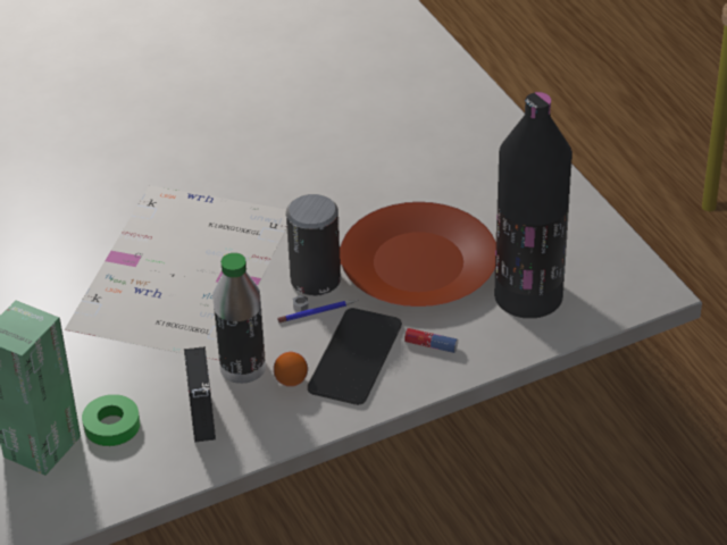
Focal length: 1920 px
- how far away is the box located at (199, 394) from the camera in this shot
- Roughly 2.22 meters.
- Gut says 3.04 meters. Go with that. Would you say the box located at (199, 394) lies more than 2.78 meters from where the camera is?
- No.
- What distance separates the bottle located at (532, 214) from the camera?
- 2.31 meters from the camera.
